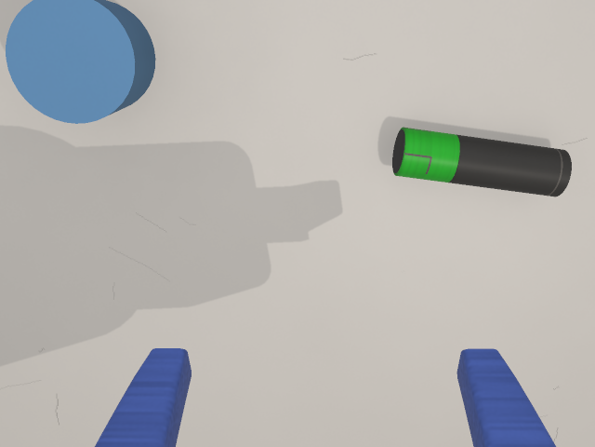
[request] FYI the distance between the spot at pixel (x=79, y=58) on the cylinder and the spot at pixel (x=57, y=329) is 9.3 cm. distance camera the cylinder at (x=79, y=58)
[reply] 14.4 cm
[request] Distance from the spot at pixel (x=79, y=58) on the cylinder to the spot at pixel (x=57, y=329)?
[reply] 9.3 cm
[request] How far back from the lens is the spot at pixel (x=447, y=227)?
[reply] 18.8 cm
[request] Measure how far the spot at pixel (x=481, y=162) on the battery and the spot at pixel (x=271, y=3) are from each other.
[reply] 7.4 cm
